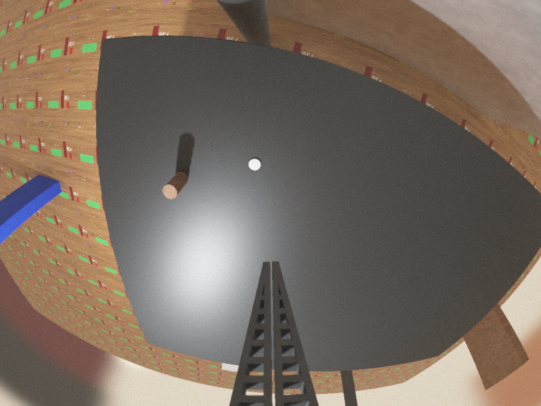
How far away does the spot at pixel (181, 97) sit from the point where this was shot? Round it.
30 cm.
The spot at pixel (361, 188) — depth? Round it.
37 cm.
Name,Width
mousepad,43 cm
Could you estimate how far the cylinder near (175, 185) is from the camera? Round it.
33 cm.
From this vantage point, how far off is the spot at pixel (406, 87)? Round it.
88 cm.
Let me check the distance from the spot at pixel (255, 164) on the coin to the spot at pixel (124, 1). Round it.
126 cm.
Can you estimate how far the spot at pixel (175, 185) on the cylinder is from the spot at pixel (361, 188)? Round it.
31 cm.
